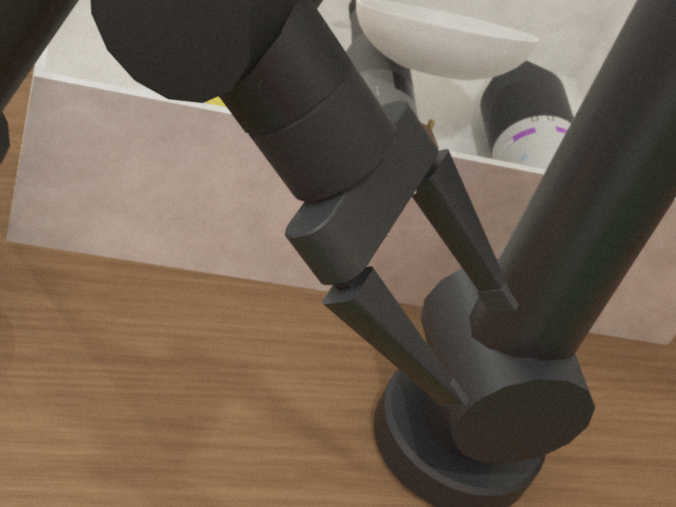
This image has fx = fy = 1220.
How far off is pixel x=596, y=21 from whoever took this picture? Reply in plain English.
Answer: Close to 1.34 m.
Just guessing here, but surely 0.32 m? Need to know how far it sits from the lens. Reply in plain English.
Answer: Looks like 1.34 m.
